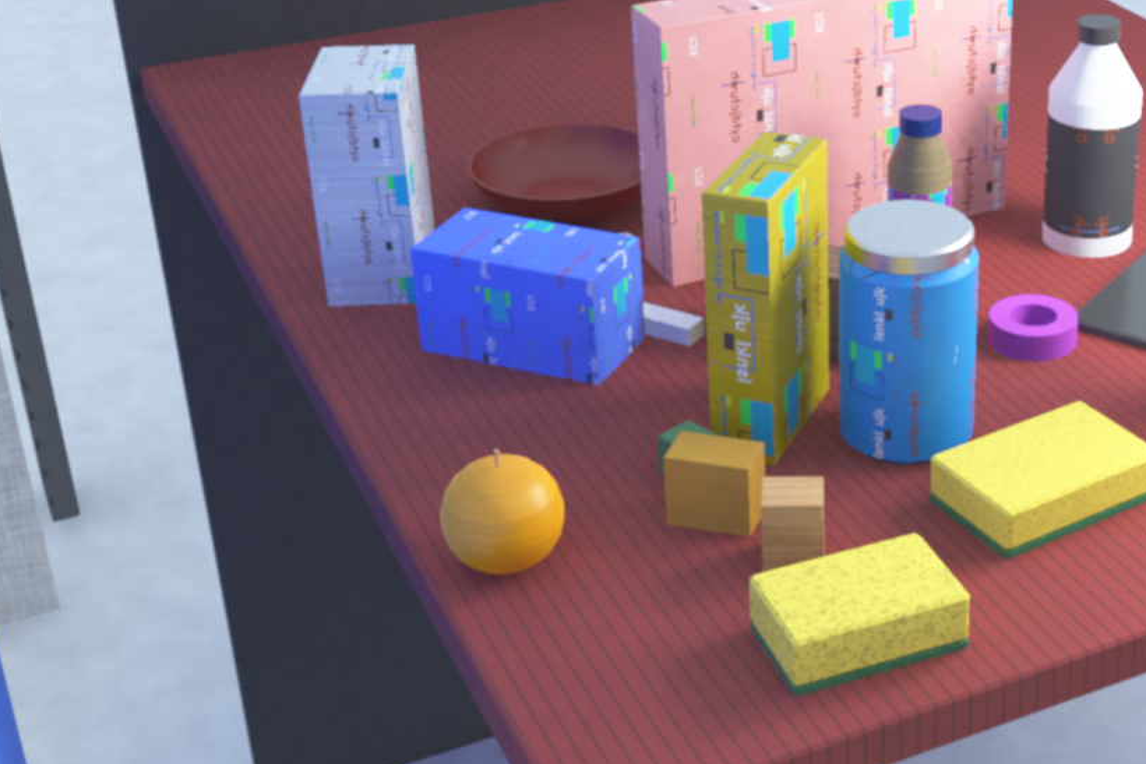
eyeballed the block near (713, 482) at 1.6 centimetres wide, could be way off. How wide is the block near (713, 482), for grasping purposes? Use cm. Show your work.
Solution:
Distance ≈ 110.7 cm
Edges: (665, 476), (762, 490)
Apparent size = √((762 − 665)² + (490 − 476)²) = 98 px
Focal length ≈ 1960 px
Actual size = distance × apparent size / focal length = 110.7 × 98 / 1960 = 5.5 cm
